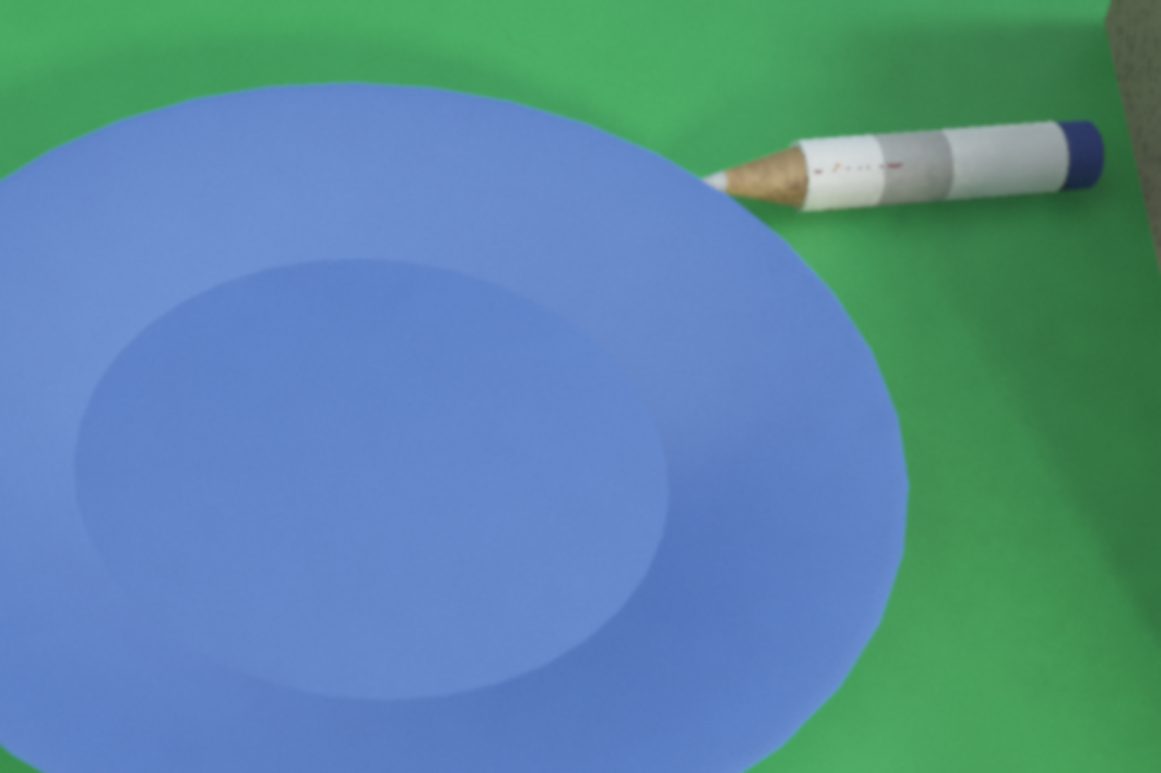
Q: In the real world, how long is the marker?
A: The span of the marker along its longest direction is 95 mm.
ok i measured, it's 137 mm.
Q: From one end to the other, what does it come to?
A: The longest visible dimension of the marker is 137 mm.
